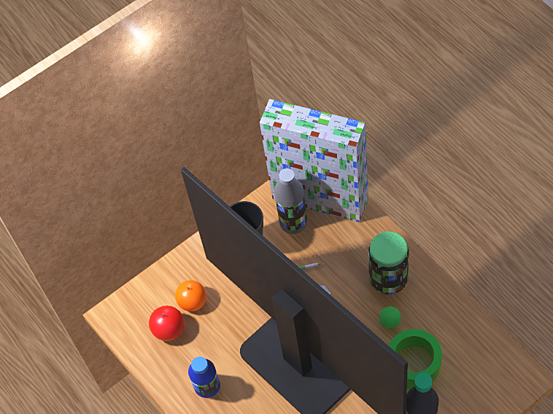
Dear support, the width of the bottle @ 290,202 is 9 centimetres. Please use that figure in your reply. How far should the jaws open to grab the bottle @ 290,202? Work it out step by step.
Physical span: about 9.0 cm (your figure)
Answer: 9.0 cm
